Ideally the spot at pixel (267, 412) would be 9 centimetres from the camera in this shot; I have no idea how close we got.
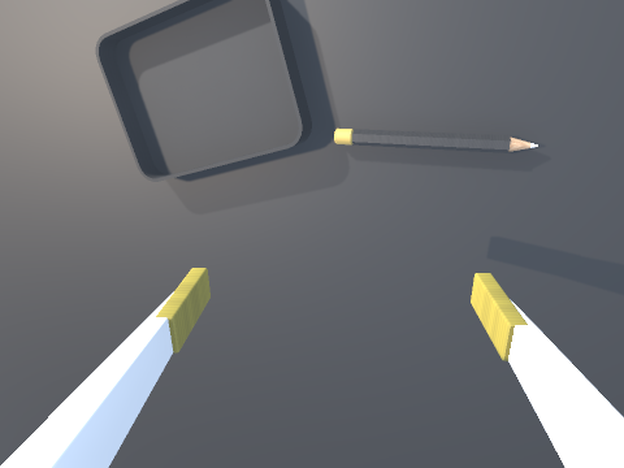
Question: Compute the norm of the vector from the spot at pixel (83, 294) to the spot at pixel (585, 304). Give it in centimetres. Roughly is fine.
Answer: Around 39 centimetres.

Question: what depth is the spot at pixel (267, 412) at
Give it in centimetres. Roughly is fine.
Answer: Around 35 centimetres.

